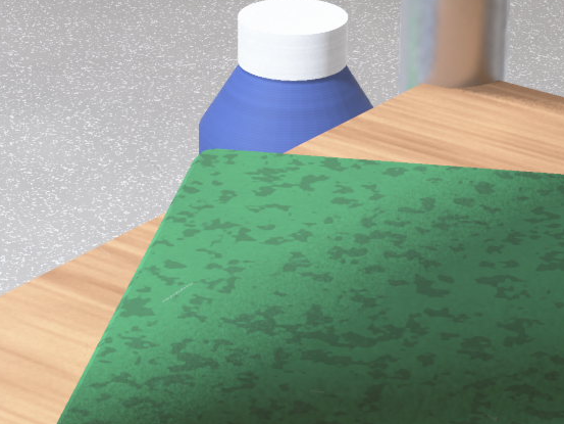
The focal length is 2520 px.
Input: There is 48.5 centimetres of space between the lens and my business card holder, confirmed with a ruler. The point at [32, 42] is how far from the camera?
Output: 97.2 centimetres
